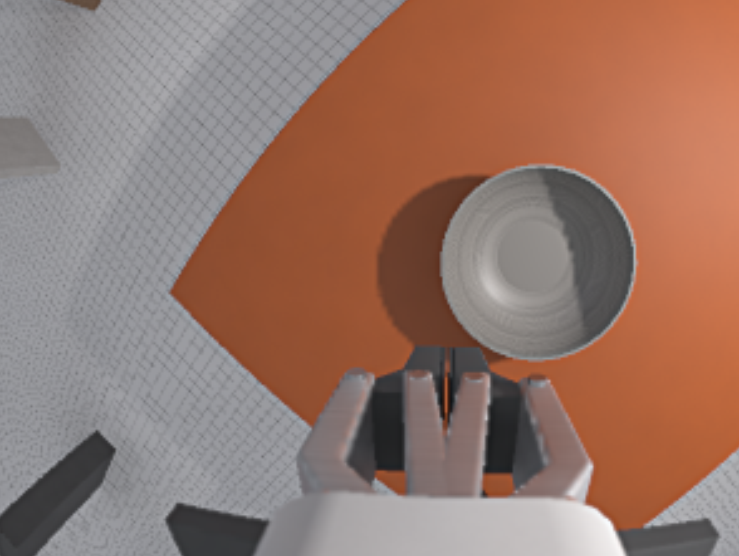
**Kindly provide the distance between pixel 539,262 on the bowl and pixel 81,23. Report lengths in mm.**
Roughly 2028 mm.

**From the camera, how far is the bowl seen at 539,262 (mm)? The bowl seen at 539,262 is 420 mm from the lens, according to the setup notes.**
420 mm.

